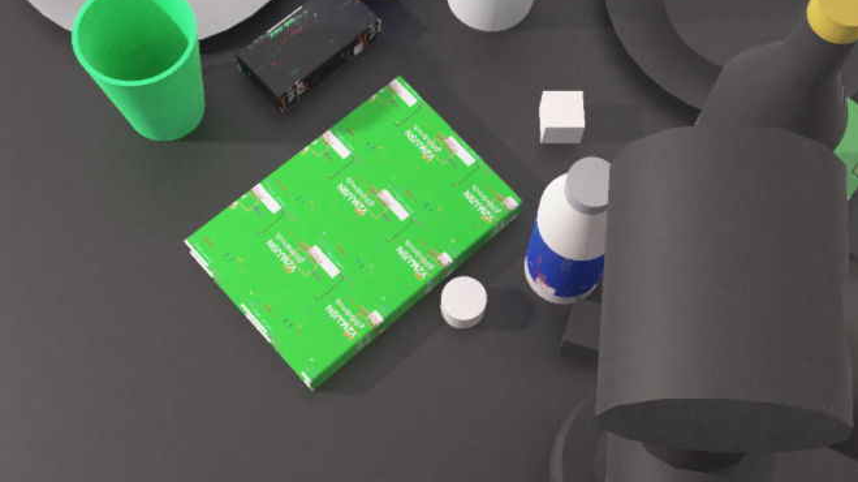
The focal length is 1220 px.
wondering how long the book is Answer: 180 millimeters end to end.
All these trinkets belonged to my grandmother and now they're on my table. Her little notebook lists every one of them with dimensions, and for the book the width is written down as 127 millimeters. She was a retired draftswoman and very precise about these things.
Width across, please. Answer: Using the given value, 127 millimeters.
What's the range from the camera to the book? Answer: 796 millimeters from the camera.
